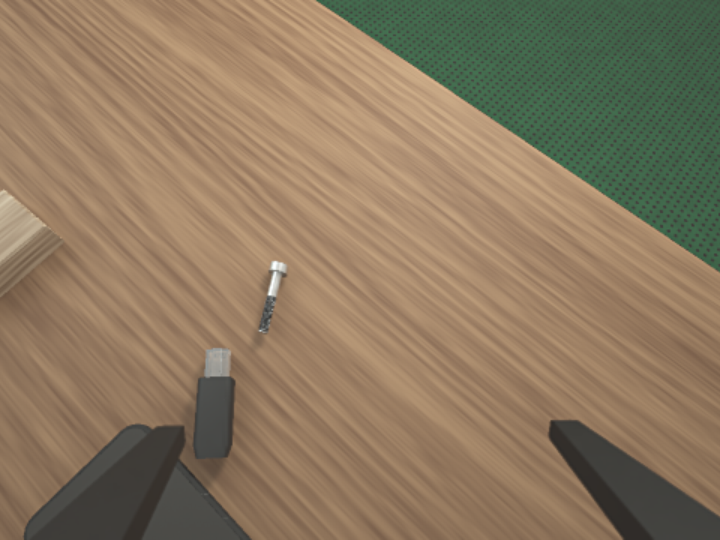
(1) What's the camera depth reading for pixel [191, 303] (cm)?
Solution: 24.4
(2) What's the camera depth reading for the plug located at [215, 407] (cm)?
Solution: 21.1
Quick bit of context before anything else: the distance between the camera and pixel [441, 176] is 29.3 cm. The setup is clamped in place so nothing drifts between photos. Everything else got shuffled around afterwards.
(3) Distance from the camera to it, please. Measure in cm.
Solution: 29.3
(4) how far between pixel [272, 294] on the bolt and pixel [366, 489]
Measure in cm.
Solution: 11.2
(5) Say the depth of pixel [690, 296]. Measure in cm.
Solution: 27.7
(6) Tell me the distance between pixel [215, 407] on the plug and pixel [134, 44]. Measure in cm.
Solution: 27.4
